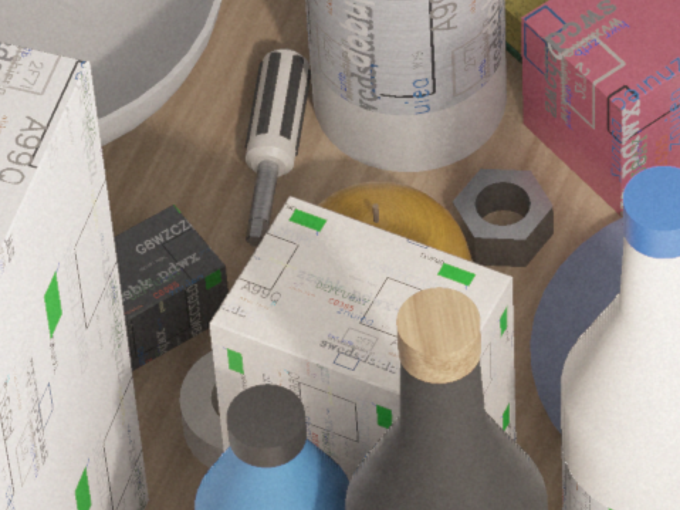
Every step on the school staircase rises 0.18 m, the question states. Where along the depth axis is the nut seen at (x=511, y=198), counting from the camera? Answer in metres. 2.03 m.
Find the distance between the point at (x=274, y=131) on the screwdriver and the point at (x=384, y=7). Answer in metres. 0.1 m.
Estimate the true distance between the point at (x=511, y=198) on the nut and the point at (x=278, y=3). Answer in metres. 0.16 m.
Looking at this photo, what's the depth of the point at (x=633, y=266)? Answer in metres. 1.67 m.
